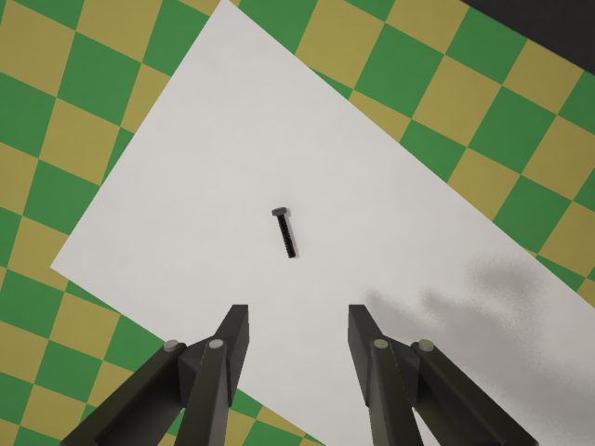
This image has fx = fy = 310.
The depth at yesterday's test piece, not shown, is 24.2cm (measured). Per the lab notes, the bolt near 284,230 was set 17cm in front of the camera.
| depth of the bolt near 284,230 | 17cm |
